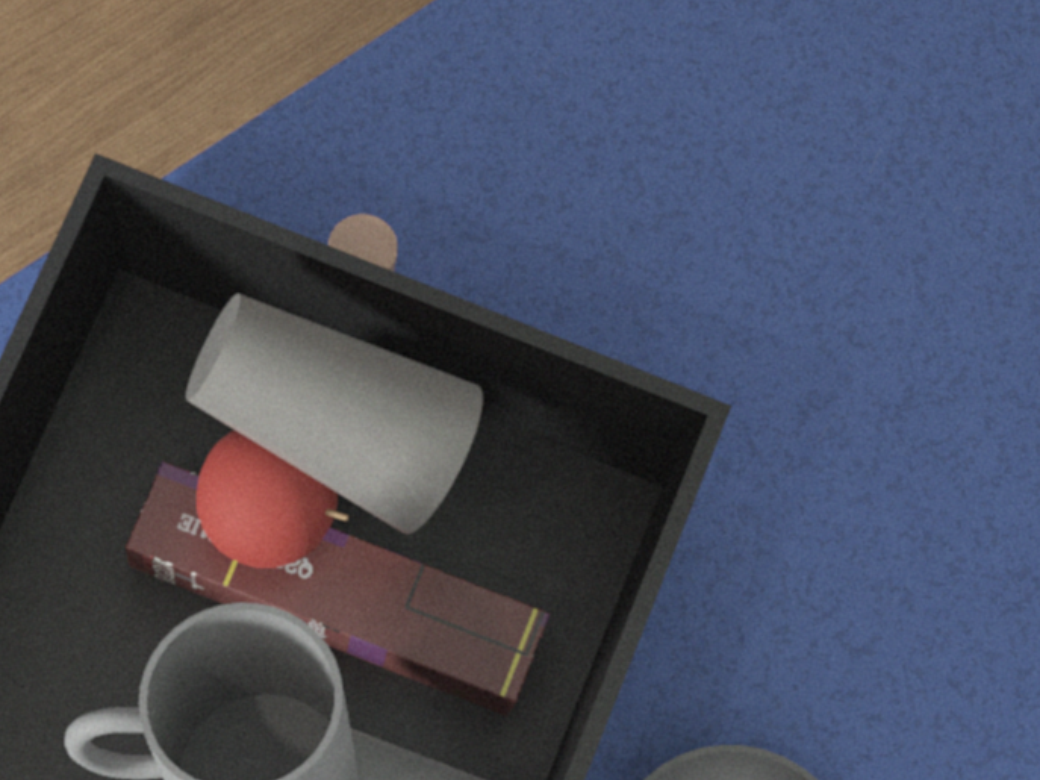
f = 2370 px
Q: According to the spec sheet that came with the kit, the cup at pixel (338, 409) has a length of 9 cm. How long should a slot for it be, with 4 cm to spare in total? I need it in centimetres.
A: 13 cm
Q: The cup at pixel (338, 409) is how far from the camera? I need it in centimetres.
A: 75.3 cm
